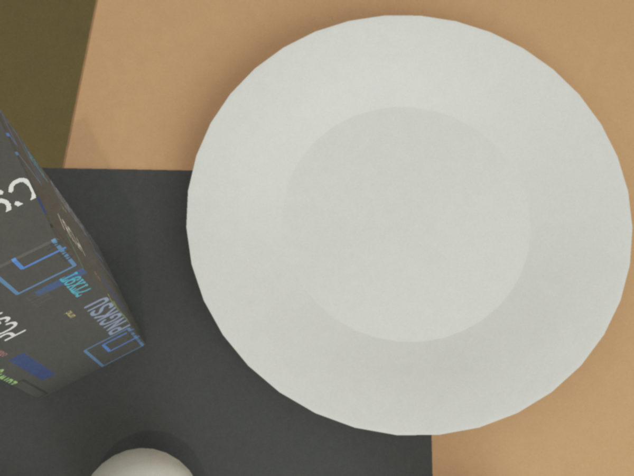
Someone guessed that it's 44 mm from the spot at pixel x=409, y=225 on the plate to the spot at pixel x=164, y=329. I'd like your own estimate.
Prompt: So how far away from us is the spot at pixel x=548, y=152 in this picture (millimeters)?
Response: Approx. 567 mm

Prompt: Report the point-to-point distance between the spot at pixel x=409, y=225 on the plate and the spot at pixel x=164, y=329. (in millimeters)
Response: Approx. 160 mm

